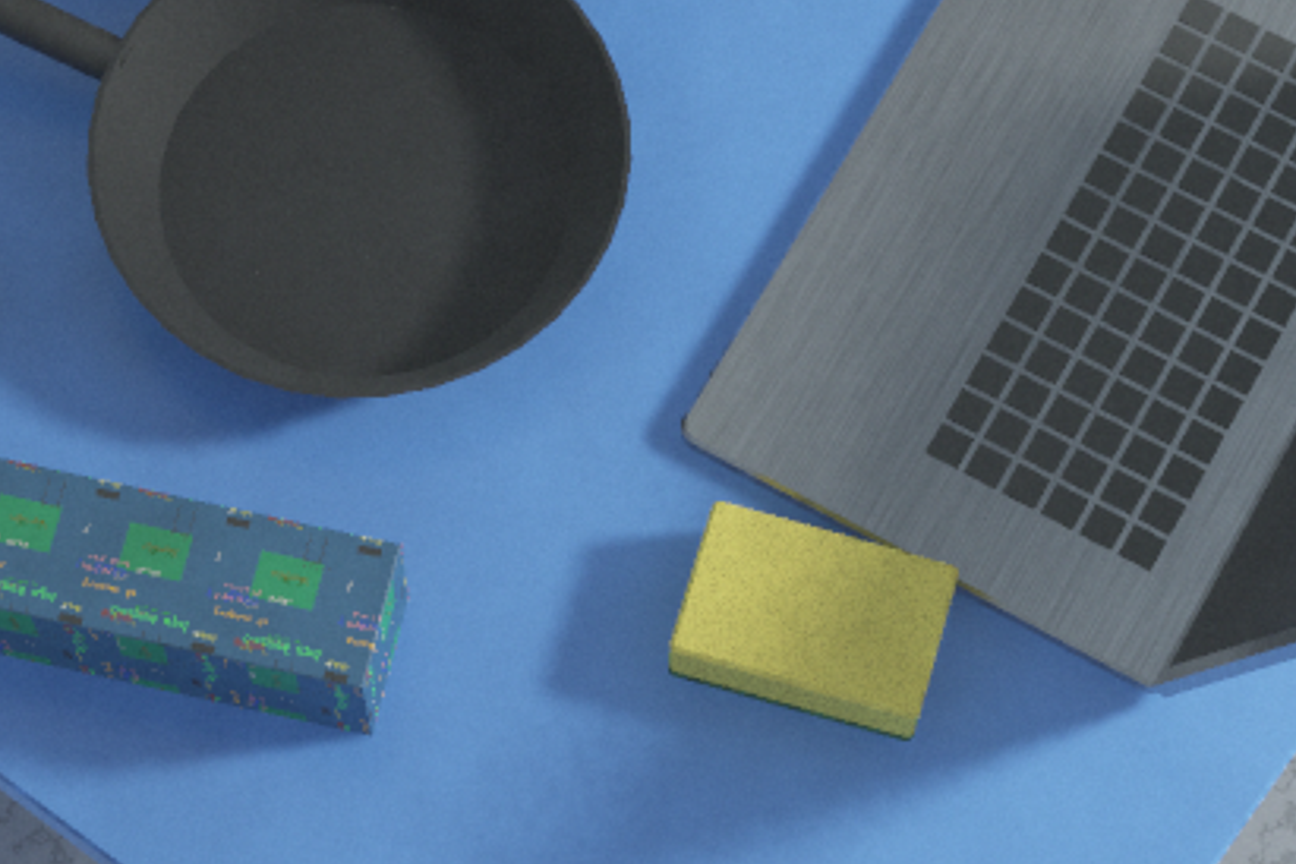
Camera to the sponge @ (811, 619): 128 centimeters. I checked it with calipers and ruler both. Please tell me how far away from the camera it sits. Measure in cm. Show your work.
Distance ≈ 128.0 cm (as stated)
No estimate is needed, so the answer is 128.0 cm.
